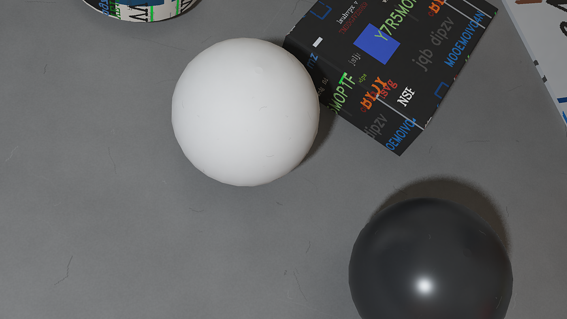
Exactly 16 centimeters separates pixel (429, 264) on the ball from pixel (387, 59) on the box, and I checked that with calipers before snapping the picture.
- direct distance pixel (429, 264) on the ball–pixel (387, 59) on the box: 16 centimeters
